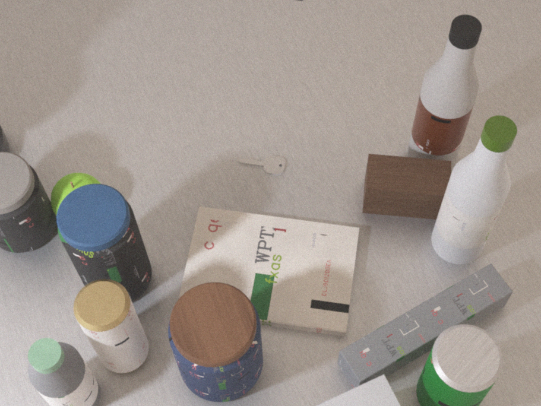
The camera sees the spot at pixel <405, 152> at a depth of 1.055 meters.
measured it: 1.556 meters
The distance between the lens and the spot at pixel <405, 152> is 1.556 meters.
